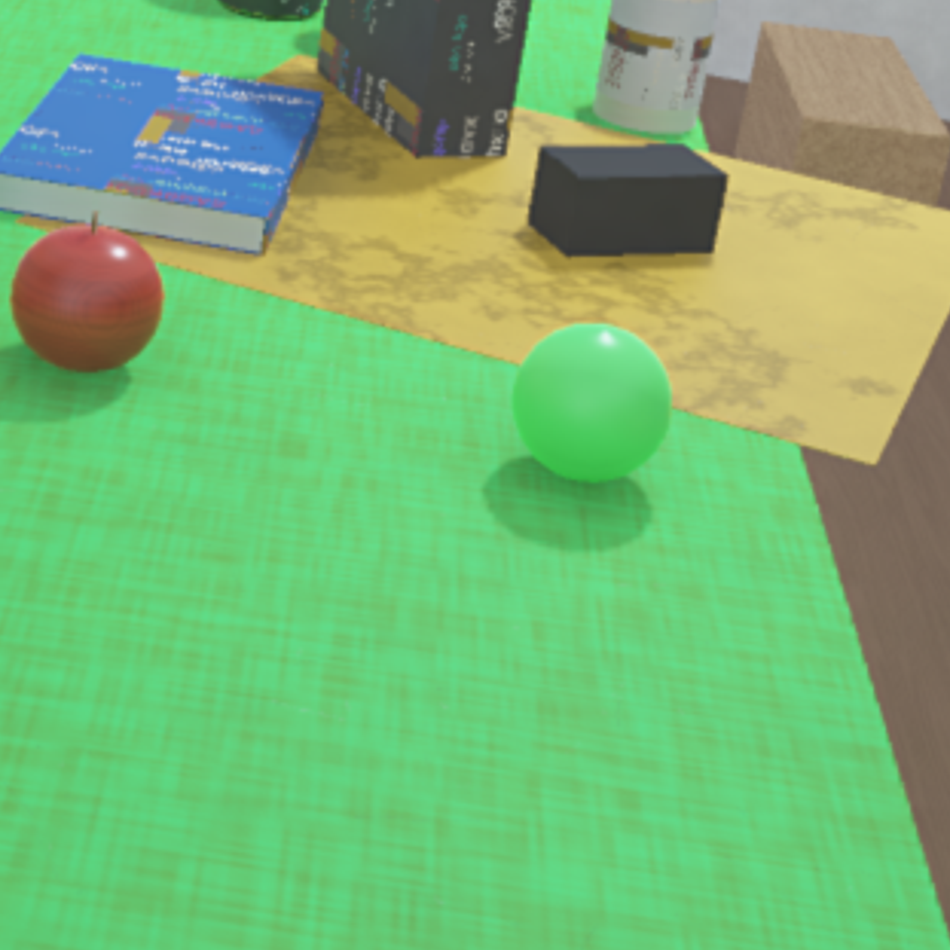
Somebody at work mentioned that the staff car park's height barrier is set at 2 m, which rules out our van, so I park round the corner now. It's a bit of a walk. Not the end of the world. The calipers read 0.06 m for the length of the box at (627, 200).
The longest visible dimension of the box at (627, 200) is 0.06 m.
